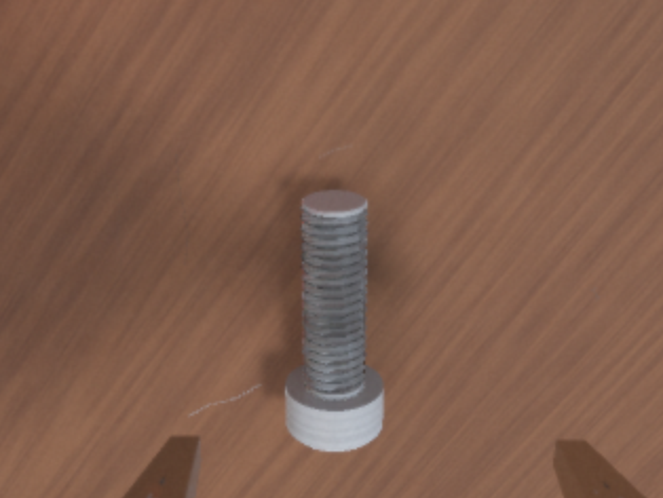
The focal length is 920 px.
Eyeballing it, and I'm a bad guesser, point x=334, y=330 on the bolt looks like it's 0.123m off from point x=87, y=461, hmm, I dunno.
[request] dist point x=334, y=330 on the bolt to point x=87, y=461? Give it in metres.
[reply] 0.066m
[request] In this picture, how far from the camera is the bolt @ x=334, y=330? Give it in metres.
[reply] 0.166m
